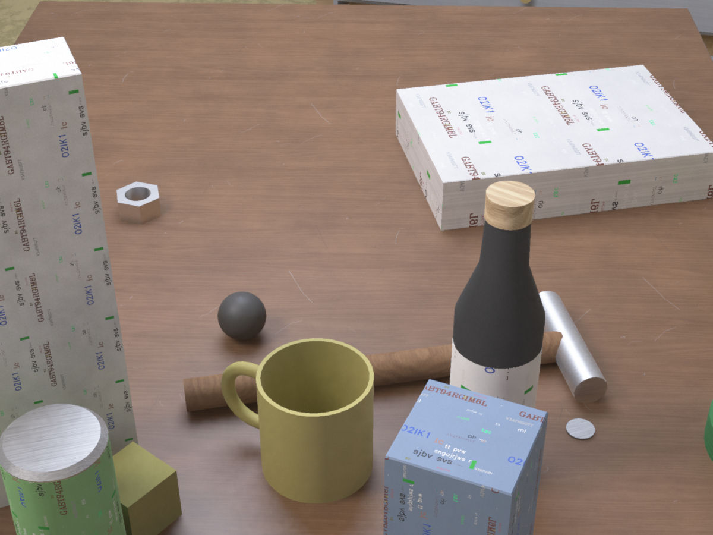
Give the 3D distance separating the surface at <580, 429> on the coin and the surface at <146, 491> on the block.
325 mm
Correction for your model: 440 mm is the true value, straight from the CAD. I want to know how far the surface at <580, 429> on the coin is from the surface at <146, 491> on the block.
440 mm
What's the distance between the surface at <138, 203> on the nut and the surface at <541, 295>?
524 mm
